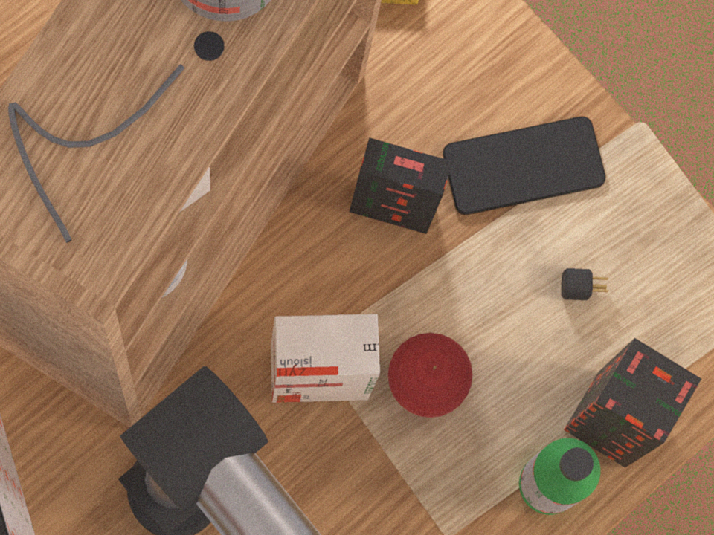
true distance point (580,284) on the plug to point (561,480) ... 25 centimeters.
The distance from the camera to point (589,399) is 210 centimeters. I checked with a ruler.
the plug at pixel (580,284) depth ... 220 centimeters.
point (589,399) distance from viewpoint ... 210 centimeters.
